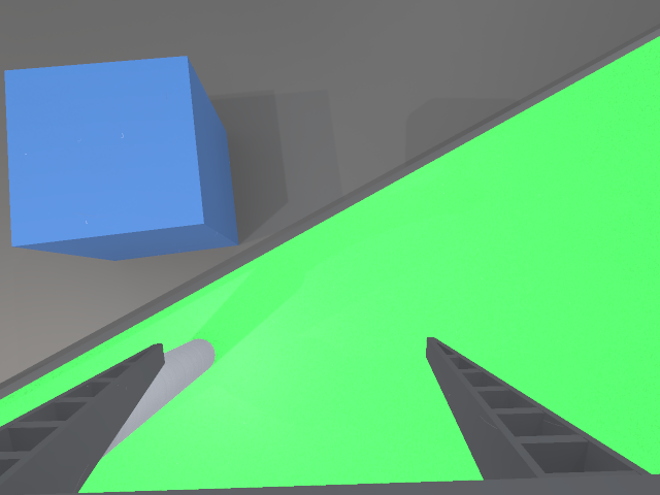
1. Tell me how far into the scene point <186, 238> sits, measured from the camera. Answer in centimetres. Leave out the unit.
12
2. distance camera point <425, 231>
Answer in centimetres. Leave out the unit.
101.3
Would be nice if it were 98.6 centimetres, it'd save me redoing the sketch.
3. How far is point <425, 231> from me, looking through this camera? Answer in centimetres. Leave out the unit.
101.3
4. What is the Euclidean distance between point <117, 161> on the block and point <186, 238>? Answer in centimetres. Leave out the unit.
3.2
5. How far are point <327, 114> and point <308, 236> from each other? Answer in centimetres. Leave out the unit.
82.8
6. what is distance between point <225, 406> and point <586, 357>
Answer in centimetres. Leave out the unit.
102.7
